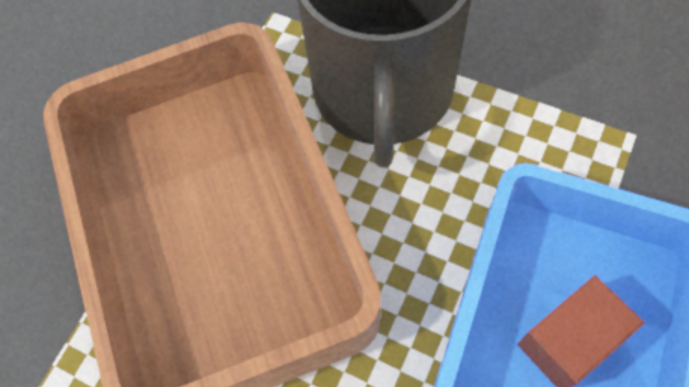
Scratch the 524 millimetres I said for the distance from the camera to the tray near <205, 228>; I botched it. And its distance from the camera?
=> 375 millimetres
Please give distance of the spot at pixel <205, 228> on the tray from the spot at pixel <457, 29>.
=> 174 millimetres
